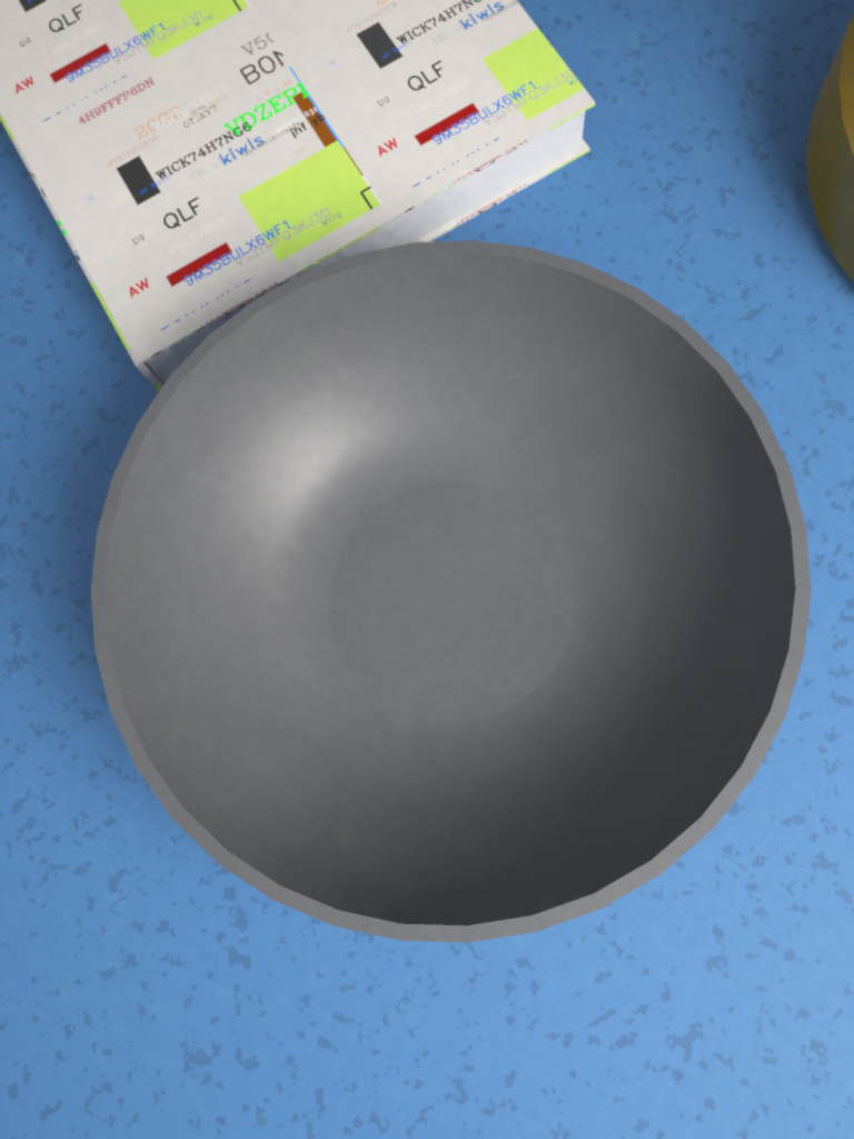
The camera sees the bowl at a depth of 23.5 cm.
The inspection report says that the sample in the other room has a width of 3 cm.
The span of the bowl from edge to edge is 14.8 cm.
